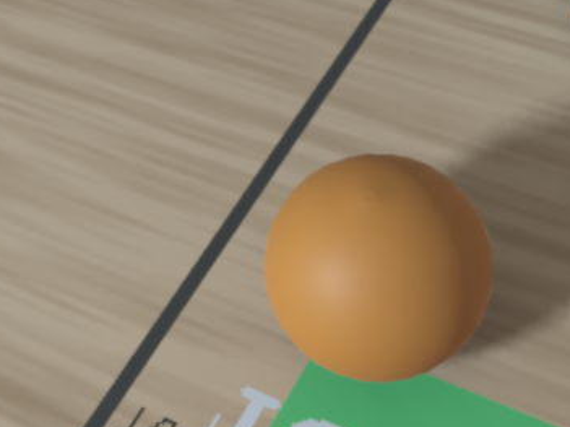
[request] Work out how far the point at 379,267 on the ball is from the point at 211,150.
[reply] 84 millimeters
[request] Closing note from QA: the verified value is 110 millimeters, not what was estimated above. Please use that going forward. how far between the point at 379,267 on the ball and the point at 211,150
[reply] 110 millimeters
